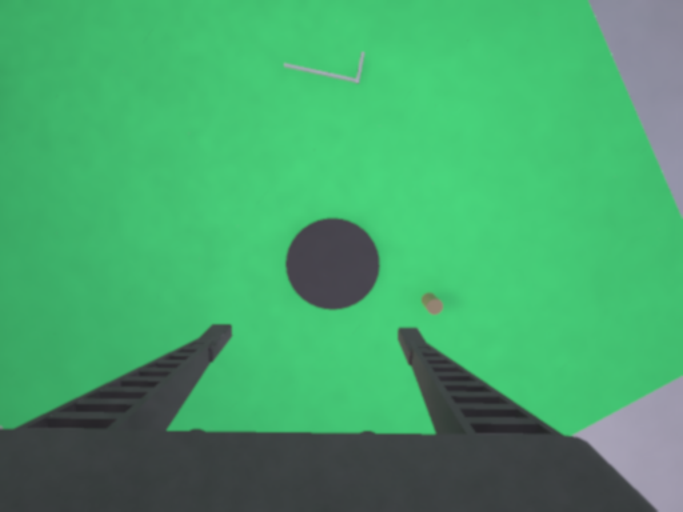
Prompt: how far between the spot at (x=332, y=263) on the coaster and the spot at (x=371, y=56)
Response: 0.2 m

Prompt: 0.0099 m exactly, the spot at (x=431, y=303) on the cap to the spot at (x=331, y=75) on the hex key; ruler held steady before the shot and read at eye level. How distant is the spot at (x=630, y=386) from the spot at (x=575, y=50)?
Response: 0.373 m

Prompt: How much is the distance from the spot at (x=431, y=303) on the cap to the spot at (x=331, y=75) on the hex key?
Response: That 0.0099 m doesn't fit this picture. I'd estimate 0.24 m.

